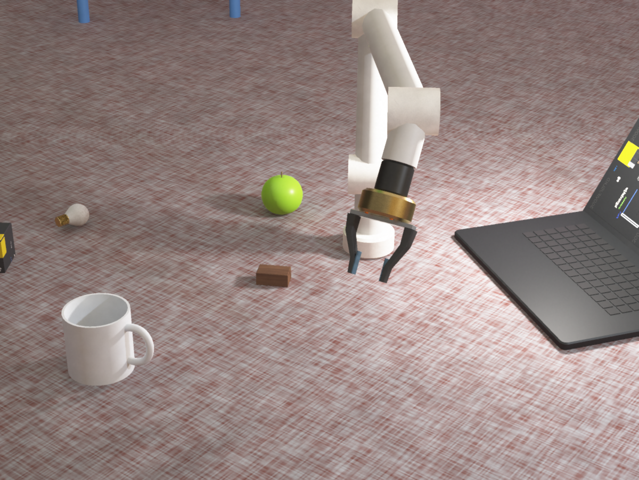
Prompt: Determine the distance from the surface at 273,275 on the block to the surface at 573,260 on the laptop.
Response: Estimated: 0.46 m.

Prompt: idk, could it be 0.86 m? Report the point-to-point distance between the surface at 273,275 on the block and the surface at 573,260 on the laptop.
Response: Close to 0.46 m.

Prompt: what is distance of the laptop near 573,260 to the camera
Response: 1.73 m.

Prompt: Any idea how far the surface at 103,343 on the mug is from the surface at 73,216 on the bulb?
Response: My estimate is 0.45 m.

